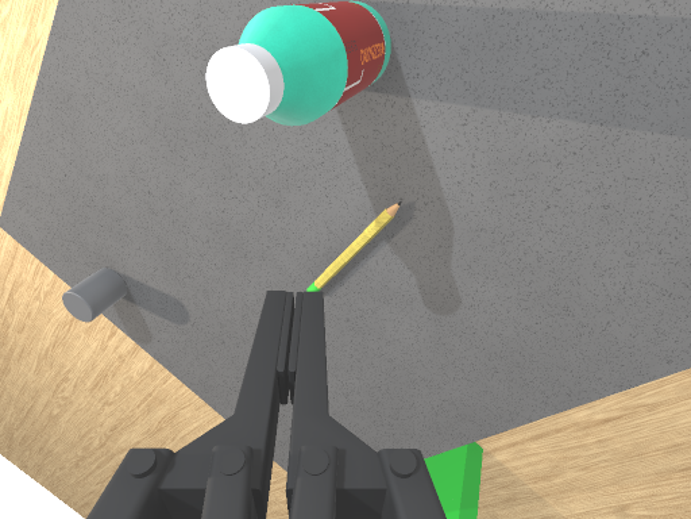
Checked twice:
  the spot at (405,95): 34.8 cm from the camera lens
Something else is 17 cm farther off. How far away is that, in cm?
51.8 cm
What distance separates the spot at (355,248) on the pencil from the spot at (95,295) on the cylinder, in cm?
36.3 cm
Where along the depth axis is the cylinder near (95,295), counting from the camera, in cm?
55.6 cm
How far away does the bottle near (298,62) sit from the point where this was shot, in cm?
21.9 cm
